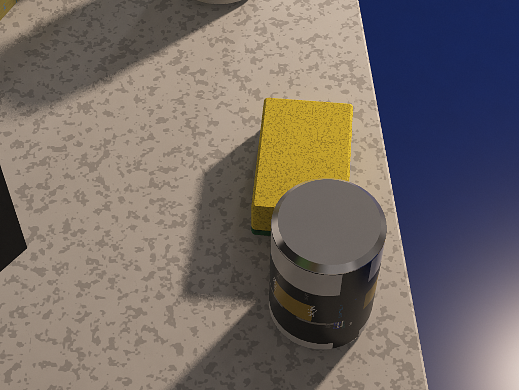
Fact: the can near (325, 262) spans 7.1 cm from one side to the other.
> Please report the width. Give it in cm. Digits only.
7.1
